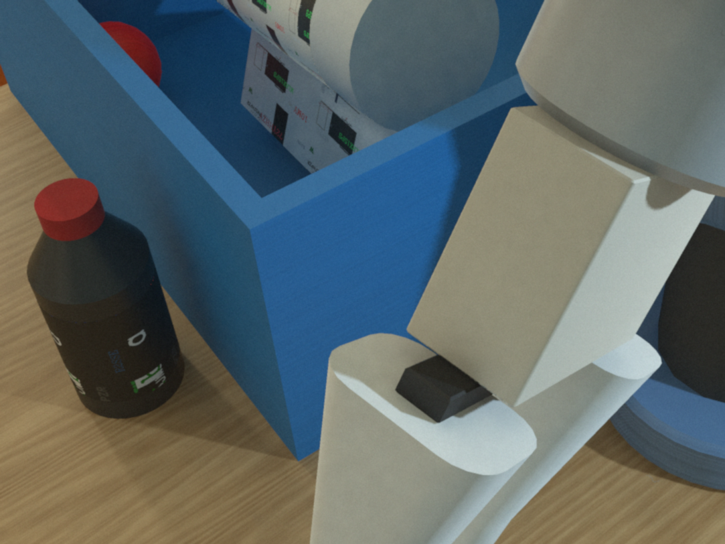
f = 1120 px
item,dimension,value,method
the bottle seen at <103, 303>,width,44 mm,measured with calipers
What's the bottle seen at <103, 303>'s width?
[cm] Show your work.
True size = 4.4 cm (given)
There's nothing to calculate: the width is 4.4 cm.
